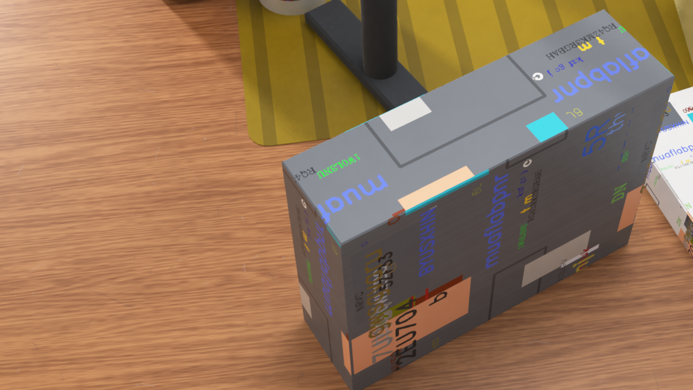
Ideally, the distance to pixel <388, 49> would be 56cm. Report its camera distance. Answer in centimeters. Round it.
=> 78cm
